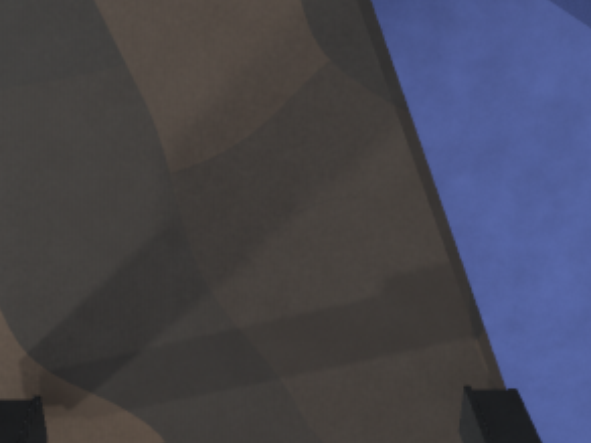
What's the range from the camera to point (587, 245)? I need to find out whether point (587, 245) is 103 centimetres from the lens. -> 117.3 centimetres or so.
